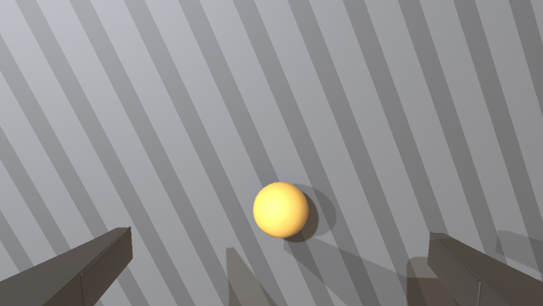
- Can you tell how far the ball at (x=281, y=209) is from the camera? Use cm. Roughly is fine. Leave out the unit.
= 17
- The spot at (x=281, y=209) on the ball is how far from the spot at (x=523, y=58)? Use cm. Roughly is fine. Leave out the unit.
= 14
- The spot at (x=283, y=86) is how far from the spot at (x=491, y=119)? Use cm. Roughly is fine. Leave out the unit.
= 10
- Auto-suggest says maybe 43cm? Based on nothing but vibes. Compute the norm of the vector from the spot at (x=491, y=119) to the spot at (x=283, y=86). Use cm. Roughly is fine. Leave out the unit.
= 10
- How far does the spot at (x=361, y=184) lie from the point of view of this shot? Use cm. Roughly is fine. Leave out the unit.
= 20
